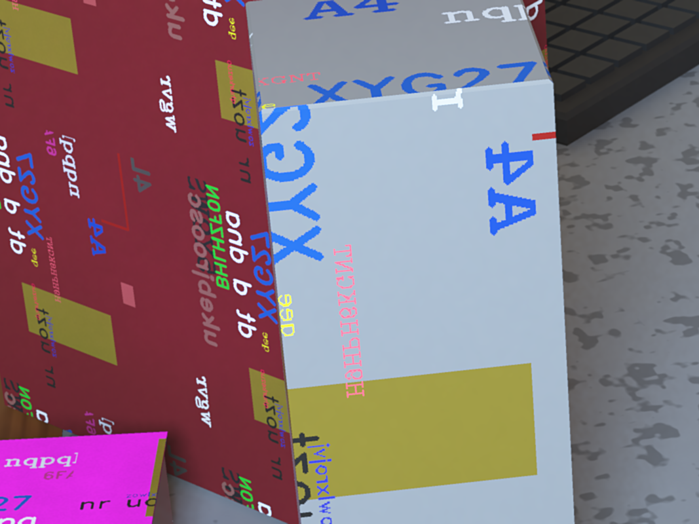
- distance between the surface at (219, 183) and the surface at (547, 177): 16.9 cm
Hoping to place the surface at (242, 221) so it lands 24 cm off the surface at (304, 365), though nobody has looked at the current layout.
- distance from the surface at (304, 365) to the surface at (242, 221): 13.6 cm
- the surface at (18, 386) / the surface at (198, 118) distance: 15.7 cm
